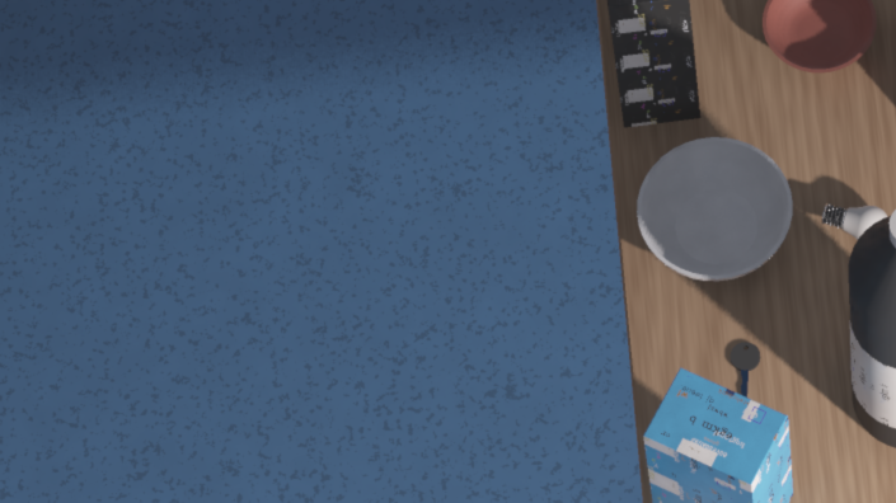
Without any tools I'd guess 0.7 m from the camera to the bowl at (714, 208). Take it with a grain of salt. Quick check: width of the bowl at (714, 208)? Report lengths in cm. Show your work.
Depth ≈ 341.9 cm
Opposite edges: (637, 208), (791, 208)
Size in the image = 791 − 637 = 154 px
Focal length ≈ 4550 px
True size = depth × size in the image ÷ focal length = 341.9 × 154 ÷ 4550 = 11.6 cm
